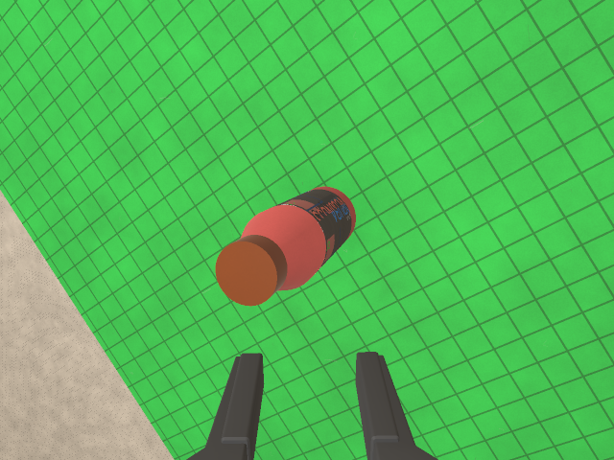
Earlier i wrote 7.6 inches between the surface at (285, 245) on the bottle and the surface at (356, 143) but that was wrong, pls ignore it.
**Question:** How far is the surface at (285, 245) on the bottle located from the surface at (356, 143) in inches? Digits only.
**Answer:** 4.9

